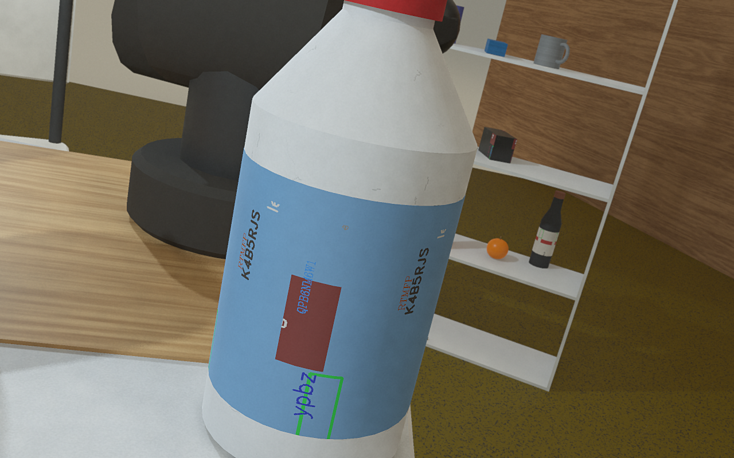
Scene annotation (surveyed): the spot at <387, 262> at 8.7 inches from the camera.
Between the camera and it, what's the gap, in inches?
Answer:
8.7 inches
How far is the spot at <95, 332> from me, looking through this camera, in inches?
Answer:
Approx. 12 inches
